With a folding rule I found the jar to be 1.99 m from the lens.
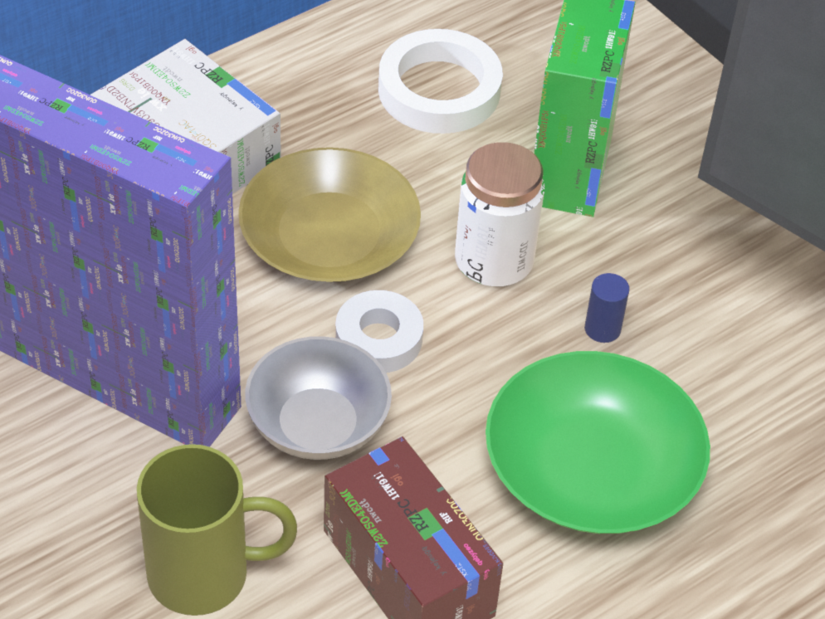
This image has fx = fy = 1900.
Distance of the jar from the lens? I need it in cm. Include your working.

Distance from the camera: about 199.0 cm (given)
There's nothing to calculate: the depth is 199.0 cm.
